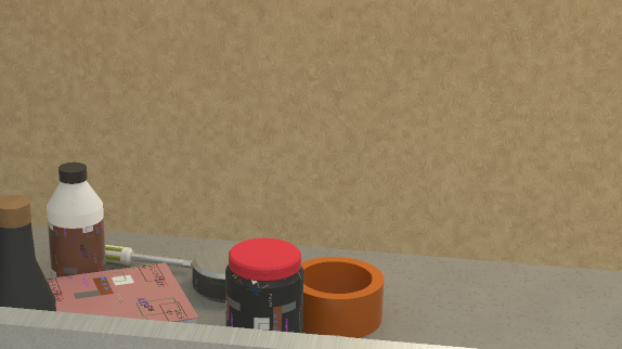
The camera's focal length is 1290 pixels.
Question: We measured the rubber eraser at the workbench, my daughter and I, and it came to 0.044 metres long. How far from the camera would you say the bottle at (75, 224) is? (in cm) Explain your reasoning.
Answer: Real size ≈ 12.1 cm
Opposite edges: (71, 162), (79, 274)
Size in the image = √((79 - 71)² + (274 - 162)²) = 112 px
Distance from the camera = focal length · real size / size in the image = 1290 · 12.1 / 112 = 139.4 cm
